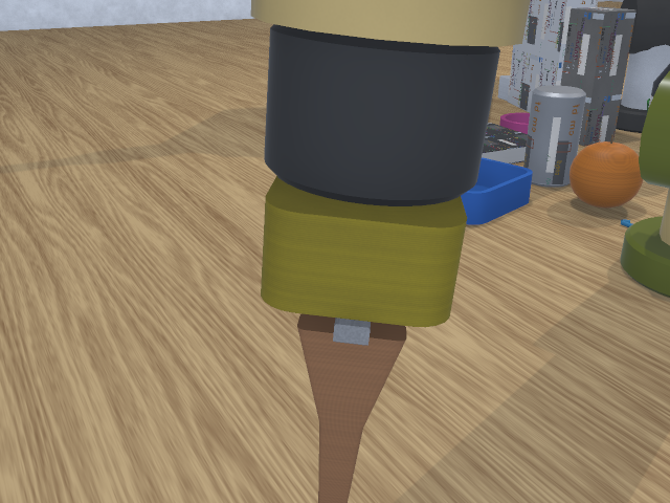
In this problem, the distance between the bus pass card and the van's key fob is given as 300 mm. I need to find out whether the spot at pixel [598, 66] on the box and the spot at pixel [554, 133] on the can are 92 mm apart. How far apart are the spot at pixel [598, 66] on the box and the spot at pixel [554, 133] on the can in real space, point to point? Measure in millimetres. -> 249 mm
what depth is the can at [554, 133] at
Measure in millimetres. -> 848 mm
